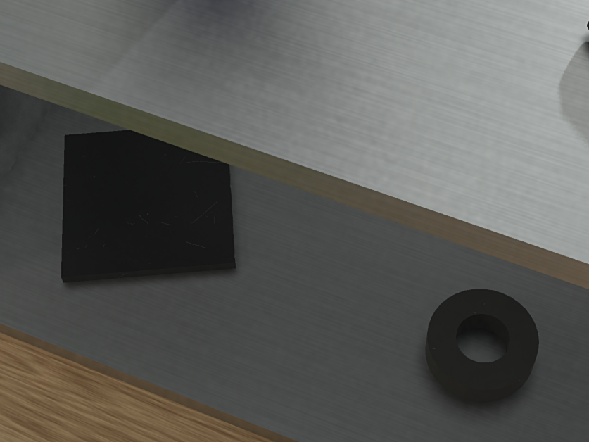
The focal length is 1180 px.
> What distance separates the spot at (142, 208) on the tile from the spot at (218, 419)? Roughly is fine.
about 15 centimeters
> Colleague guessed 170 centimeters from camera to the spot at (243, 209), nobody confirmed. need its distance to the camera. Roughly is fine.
about 77 centimeters
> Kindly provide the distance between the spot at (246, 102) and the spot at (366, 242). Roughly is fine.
about 32 centimeters
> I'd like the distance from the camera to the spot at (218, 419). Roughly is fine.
about 72 centimeters
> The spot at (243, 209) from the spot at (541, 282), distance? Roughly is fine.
about 20 centimeters
